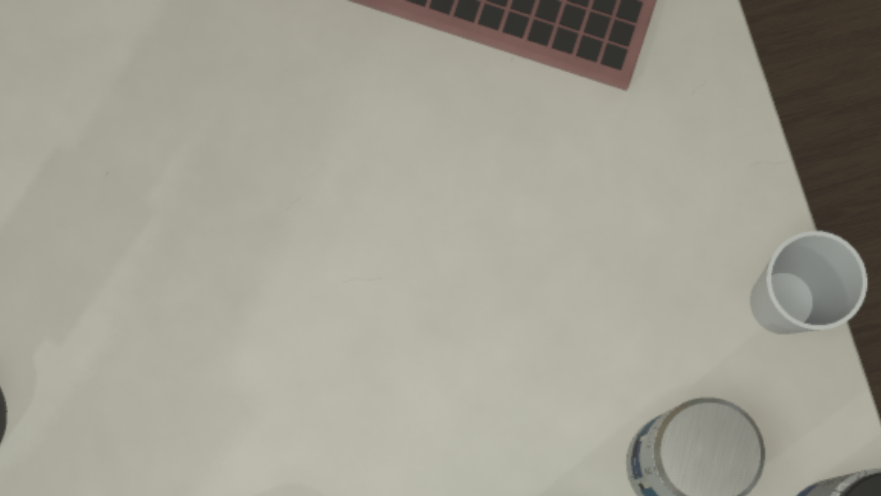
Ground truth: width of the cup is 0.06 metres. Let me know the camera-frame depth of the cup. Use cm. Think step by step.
Actual size = 6.0 cm (as stated)
Edge pixels: (754, 288), (864, 274)
Apparent size = √((864 - 754)² + (288 - 274)²) = 111 px
Focal length ≈ 1740 px
Distance = focal length · actual size / apparent size = 1740 · 6.0 / 111 = 94.1 cm
